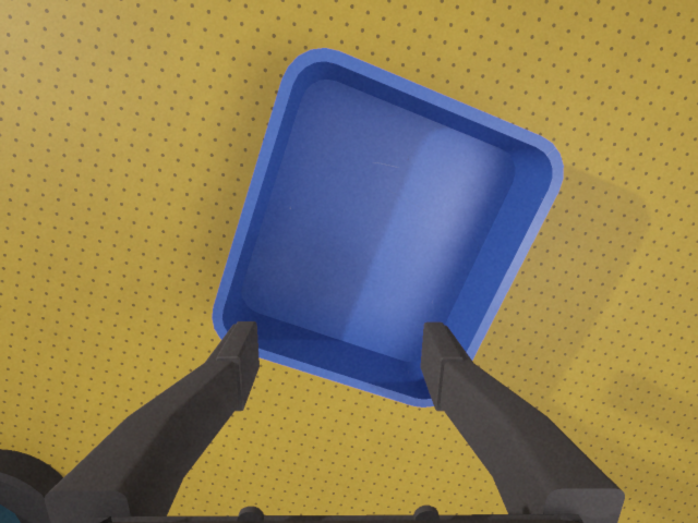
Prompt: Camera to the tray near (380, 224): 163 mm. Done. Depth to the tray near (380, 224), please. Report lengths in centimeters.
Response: 16.3 cm from the camera.

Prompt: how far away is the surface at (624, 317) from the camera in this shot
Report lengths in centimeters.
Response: The camera is 18 cm from the surface at (624, 317).

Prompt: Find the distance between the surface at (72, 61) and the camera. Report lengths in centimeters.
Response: The depth is 14.6 cm.

